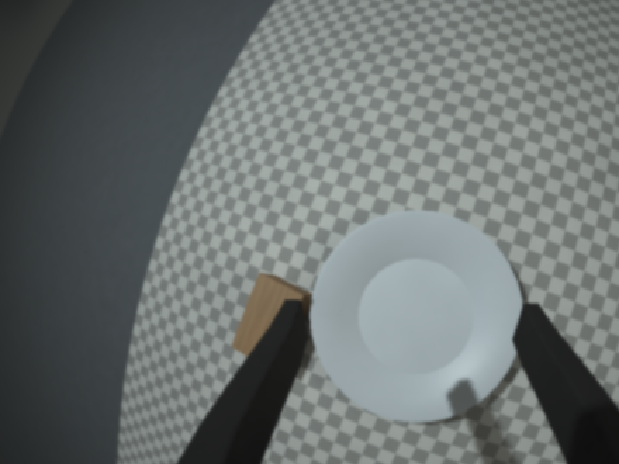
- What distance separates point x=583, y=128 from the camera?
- Around 20.1 cm.
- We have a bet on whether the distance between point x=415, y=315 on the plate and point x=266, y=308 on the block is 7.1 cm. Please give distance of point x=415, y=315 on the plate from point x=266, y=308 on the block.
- Around 10.5 cm.
